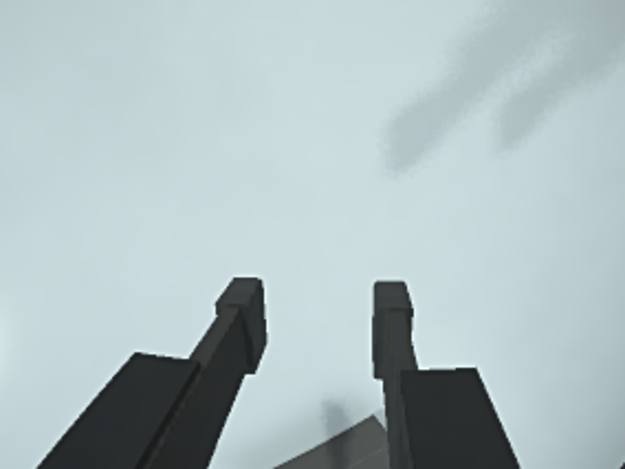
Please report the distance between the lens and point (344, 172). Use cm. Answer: 18 cm
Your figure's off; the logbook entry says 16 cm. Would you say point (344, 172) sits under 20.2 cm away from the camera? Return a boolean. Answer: true
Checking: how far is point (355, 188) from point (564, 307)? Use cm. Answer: 15.5 cm
